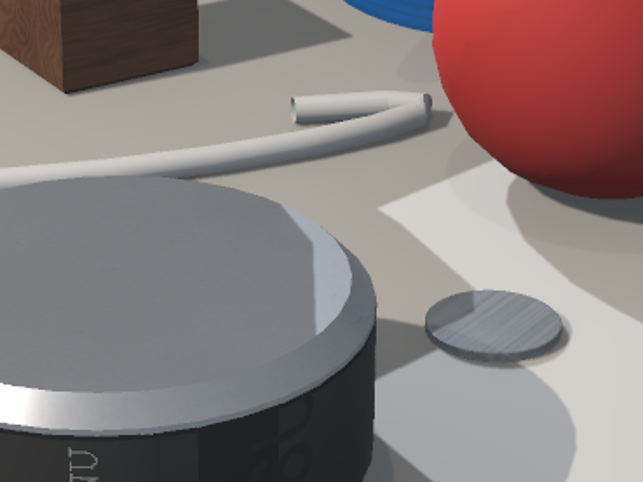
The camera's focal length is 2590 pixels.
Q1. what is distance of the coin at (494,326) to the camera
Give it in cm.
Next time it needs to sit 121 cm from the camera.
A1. 47.1cm.

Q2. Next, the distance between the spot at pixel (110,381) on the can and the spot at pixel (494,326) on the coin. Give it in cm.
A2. 10.8cm.

